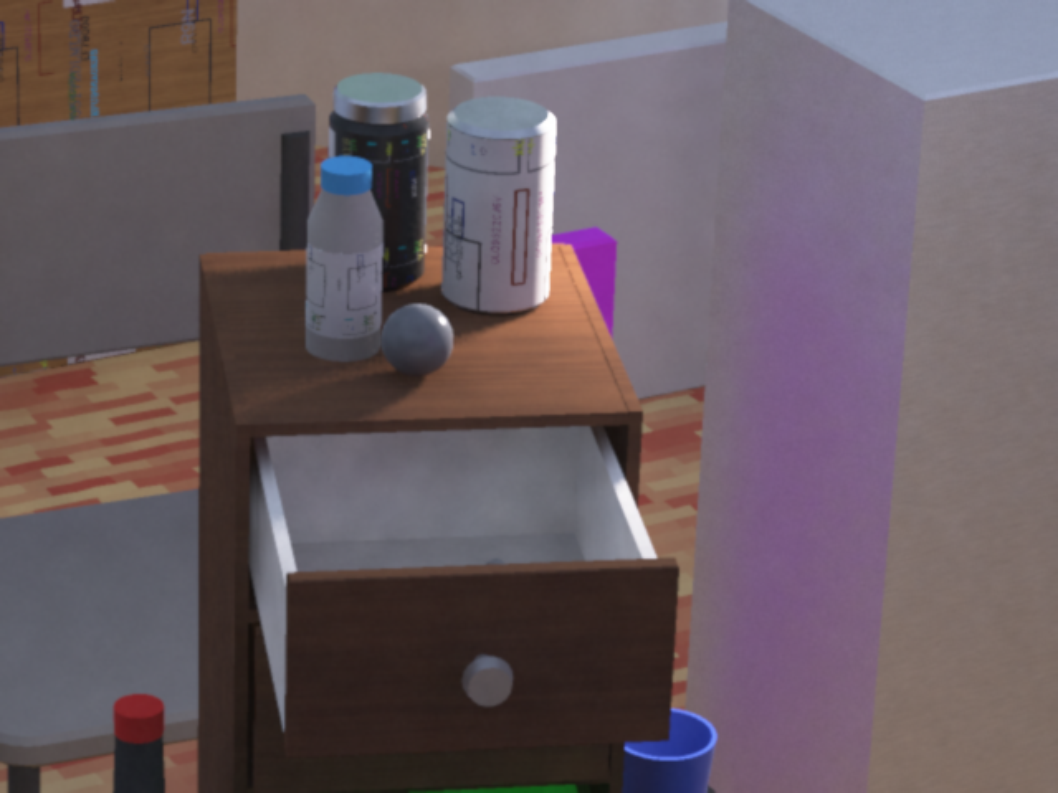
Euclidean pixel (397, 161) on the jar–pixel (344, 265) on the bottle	0.11 m.
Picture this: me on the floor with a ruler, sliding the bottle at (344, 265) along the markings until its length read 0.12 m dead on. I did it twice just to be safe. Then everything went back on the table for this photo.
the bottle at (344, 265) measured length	0.12 m.
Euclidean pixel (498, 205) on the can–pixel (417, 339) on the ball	0.12 m.
